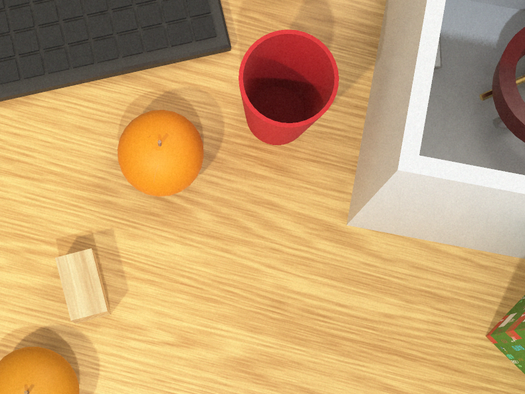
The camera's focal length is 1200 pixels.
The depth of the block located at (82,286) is 86 cm.
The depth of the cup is 91 cm.
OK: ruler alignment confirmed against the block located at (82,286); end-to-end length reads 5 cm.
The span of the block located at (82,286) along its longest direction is 5 cm.
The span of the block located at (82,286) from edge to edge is 3 cm.
